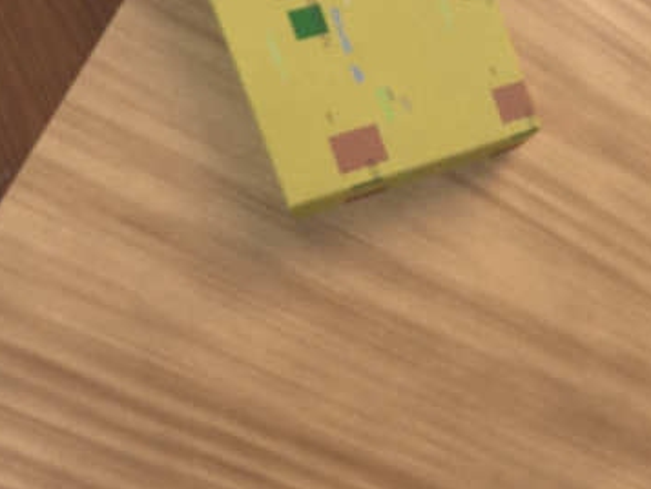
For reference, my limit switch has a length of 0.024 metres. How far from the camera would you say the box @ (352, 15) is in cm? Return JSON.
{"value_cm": 16.3}
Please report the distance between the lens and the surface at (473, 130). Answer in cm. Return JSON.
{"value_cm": 16}
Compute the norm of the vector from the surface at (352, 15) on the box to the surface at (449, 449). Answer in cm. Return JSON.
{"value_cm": 13.7}
